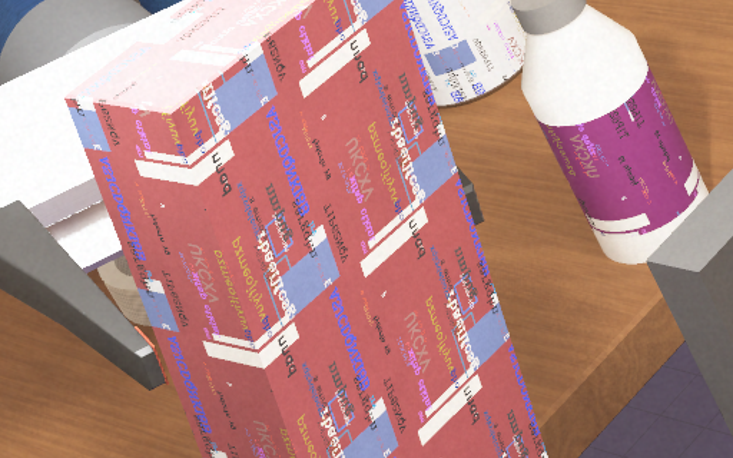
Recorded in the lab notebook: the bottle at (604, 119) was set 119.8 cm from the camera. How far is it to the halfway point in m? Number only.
0.599
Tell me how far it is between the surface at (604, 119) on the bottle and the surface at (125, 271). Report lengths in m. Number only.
0.318
